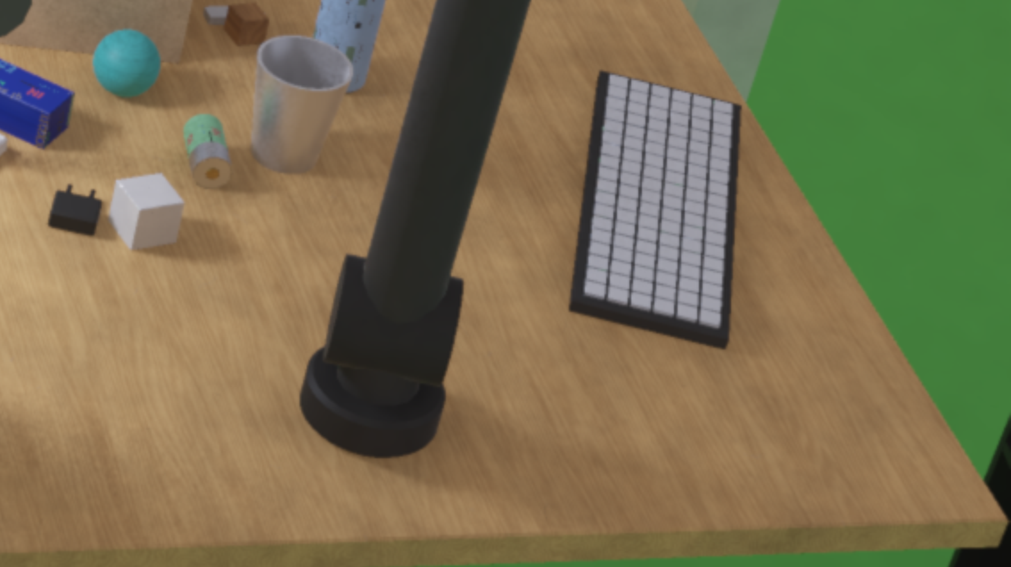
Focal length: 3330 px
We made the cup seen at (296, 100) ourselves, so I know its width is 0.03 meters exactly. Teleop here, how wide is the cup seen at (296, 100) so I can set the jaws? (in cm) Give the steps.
True span ≈ 3.0 cm (from the question)
There's nothing to calculate: the width is 3.0 cm.
